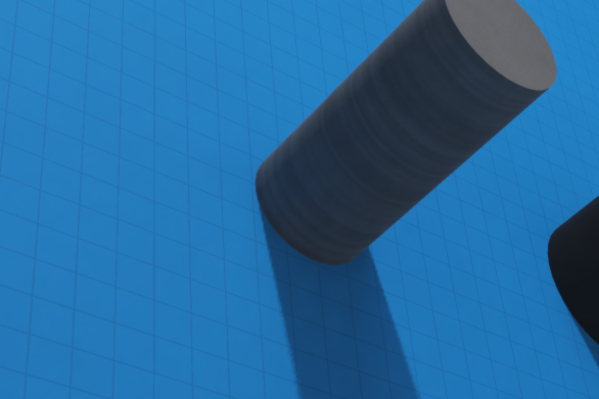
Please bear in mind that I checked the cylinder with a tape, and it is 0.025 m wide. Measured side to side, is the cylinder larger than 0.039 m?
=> no
